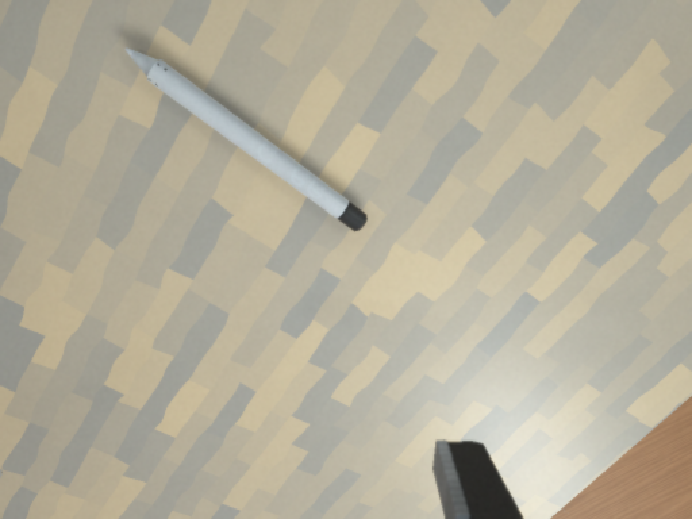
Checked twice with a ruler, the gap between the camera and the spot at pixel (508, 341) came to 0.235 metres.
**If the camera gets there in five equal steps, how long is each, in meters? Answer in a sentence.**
Going by the figure you gave, it's 0.047 metres.

